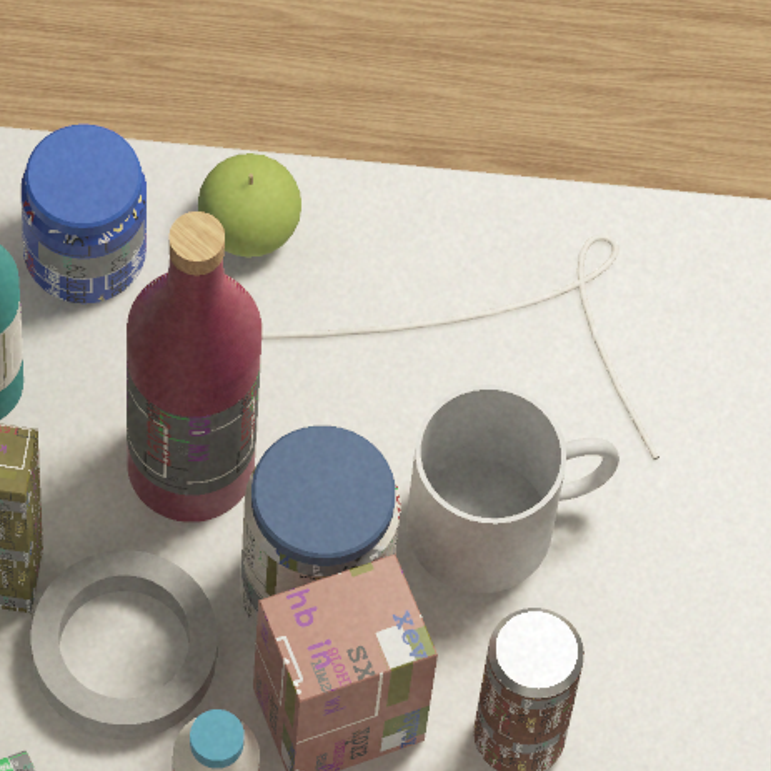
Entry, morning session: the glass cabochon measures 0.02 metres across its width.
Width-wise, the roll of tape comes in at 0.11 metres.
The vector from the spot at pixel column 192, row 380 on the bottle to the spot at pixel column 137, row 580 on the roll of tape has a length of 0.18 metres.
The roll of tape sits 2.73 metres from the camera.
